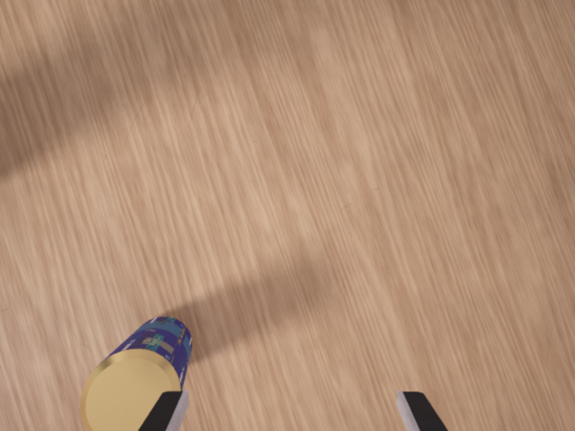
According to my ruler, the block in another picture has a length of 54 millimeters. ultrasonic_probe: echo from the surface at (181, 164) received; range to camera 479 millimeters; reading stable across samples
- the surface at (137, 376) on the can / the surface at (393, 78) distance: 540 millimeters
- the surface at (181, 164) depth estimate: 479 millimeters
